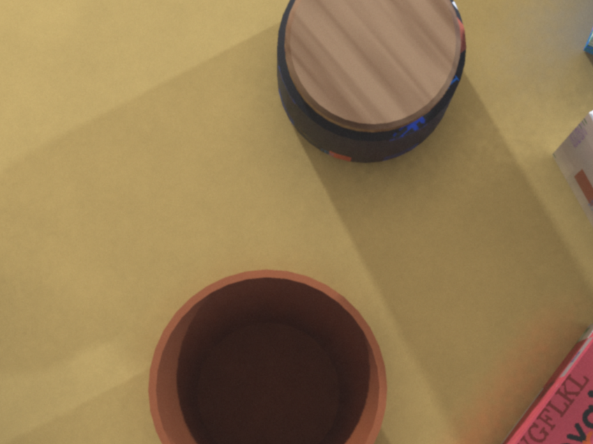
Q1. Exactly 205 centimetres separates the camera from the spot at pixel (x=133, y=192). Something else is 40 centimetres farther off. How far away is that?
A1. It works out to 245 centimetres.

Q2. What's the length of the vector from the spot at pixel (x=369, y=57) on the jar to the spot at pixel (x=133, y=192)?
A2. It comes to 22 centimetres.

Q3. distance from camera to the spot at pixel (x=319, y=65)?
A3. 188 centimetres.

